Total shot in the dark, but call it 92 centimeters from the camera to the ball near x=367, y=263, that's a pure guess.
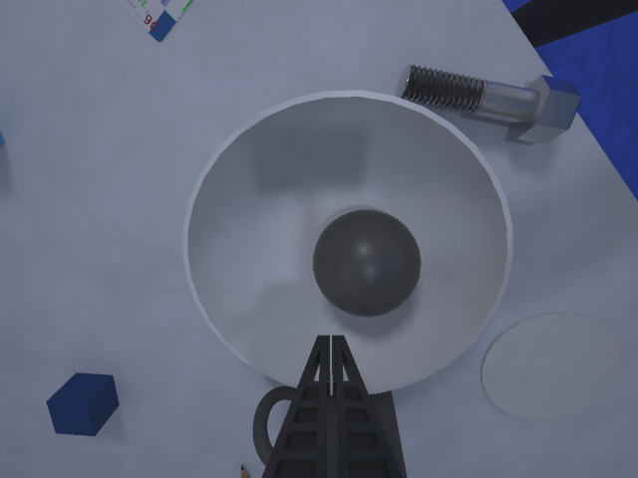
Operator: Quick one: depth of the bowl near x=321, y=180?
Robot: about 24 centimeters
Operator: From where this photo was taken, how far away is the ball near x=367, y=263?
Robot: about 18 centimeters
